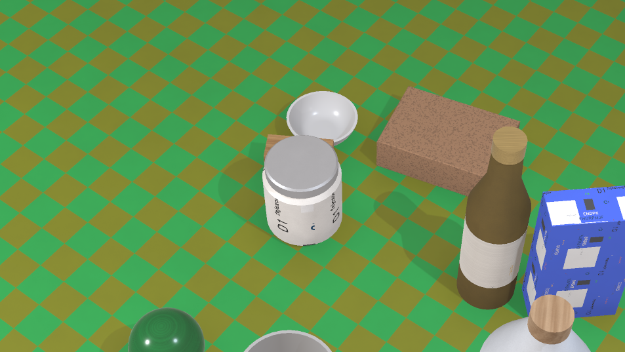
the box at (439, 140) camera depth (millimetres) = 1177
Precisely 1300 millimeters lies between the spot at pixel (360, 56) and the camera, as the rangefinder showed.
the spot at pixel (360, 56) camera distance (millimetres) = 1300
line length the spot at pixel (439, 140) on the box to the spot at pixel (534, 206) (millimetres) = 125
